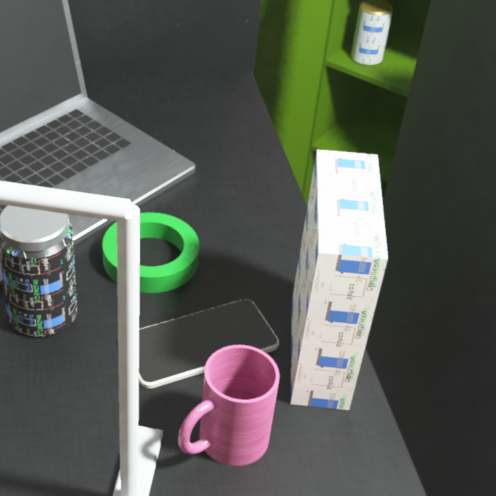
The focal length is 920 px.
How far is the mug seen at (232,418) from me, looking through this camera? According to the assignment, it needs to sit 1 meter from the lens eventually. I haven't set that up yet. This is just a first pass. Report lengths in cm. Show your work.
Actual size ≈ 6.5 cm
Edge pixels: (202, 395), (273, 415)
Size in pixels = √((273 - 202)² + (415 - 395)²) = 74 px
Depth = focal length × actual size / size in pixels = 920 × 6.5 / 74 = 80.8 cm
